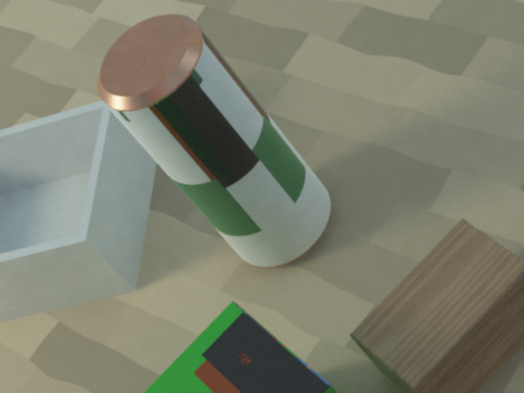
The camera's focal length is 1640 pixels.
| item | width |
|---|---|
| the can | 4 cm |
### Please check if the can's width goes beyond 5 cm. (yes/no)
no

